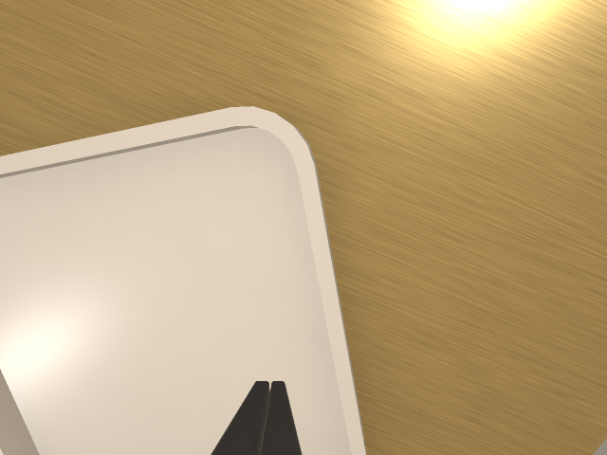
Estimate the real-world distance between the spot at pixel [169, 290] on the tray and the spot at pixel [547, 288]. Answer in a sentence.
The distance is about 174 mm.
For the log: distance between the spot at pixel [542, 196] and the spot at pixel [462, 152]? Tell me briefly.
About 39 mm apart.
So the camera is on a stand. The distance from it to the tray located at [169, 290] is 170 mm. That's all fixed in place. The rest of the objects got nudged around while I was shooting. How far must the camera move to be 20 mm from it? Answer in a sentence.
Going by the figure you gave, it's 150 mm.
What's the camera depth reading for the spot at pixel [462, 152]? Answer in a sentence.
The depth is 147 mm.
